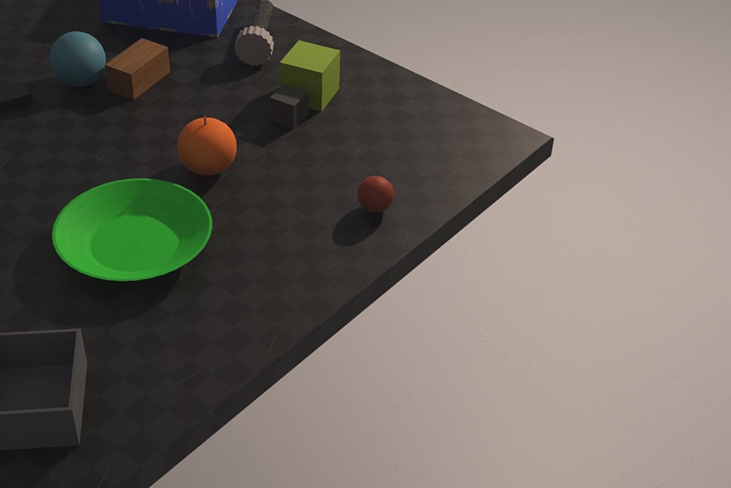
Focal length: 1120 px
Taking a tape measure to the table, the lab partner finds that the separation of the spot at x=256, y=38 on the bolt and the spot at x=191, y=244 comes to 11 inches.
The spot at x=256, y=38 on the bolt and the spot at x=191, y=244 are 11 inches apart.
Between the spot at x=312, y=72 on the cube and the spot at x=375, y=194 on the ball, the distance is 6.5 inches.
